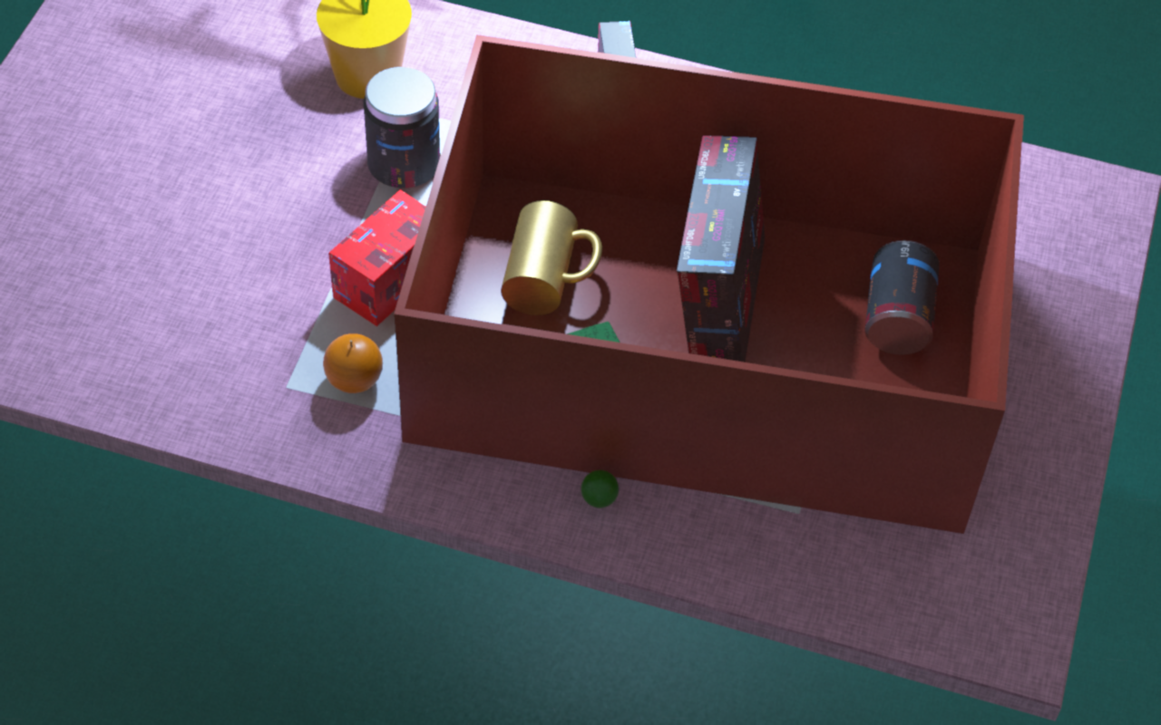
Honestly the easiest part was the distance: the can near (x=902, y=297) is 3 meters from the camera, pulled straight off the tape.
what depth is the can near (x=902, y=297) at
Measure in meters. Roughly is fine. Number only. 3
